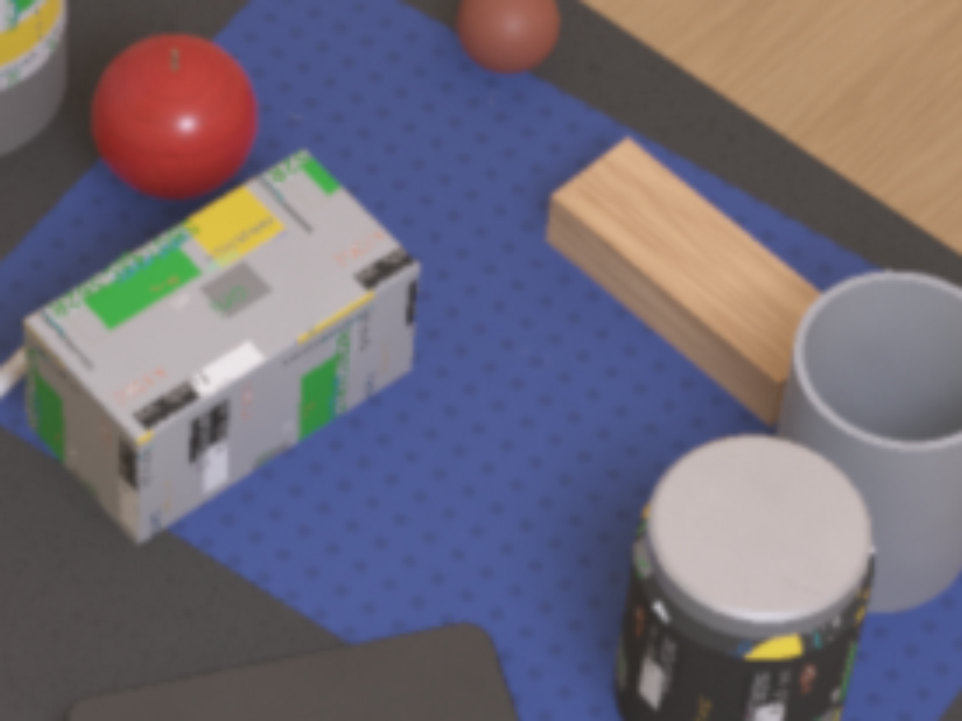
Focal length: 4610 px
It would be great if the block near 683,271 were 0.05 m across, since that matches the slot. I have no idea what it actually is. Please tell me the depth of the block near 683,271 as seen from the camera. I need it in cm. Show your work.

Physical size ≈ 4.8 cm
Endpoints: (651, 323), (731, 226)
Size in the image = sqrt((731 - 651)^2 + (323 - 226)^2) = 126 px
Depth = focal length * physical size / size in the image = 4610 * 4.8 / 126 = 175.6 cm
